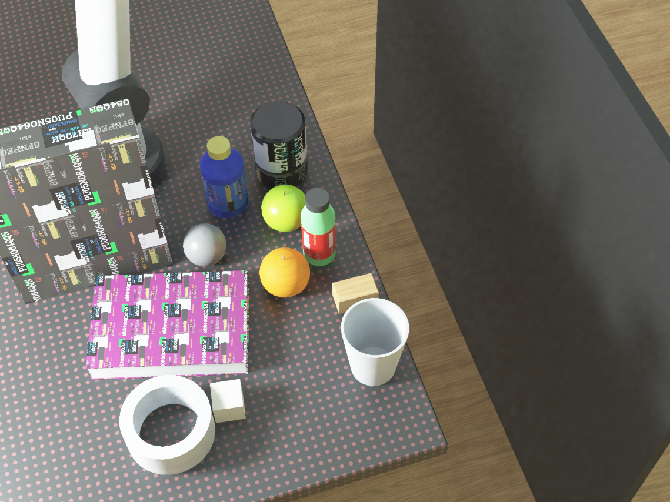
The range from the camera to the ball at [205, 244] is 131 cm.
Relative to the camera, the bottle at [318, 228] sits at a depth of 128 cm.
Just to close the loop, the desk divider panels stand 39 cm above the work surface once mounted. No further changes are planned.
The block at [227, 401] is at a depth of 121 cm.
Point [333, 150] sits 263 cm from the camera.
